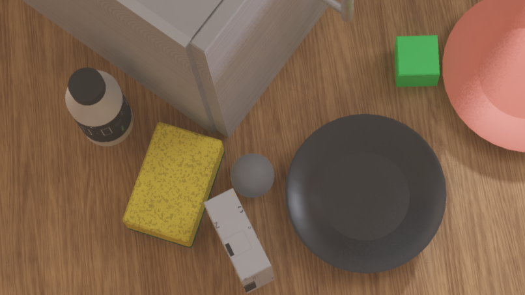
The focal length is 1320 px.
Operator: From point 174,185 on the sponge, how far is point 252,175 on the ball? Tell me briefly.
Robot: 70 mm
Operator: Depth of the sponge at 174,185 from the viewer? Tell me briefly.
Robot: Approximately 1171 mm.
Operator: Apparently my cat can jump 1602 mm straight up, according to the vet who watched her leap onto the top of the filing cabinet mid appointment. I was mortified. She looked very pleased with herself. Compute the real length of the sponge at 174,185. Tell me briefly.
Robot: Around 98 mm, longest side.
